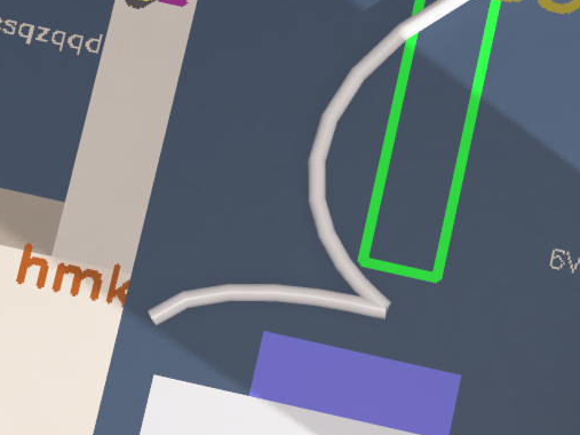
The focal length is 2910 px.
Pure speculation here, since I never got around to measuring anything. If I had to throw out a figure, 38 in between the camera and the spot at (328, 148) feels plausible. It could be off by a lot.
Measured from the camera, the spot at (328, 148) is 29.2 in away.
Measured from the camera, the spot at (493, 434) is 28.6 in away.
